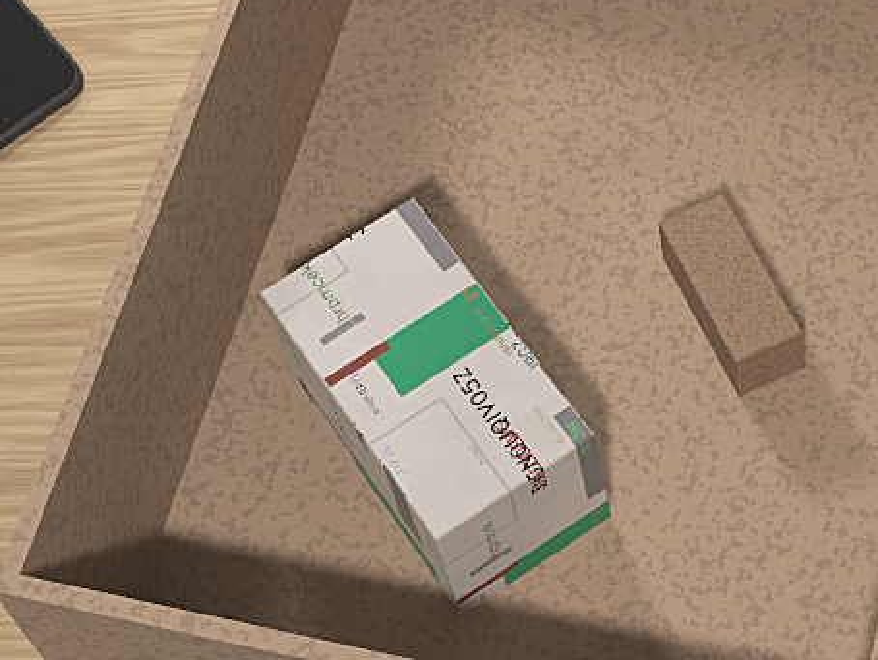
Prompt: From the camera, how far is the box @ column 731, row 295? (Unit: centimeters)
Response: Estimated at 100.7 cm.

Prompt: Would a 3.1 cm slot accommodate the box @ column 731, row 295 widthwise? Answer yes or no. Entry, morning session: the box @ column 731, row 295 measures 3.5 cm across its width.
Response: no

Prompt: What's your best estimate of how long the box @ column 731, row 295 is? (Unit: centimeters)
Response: It's 8 cm long.

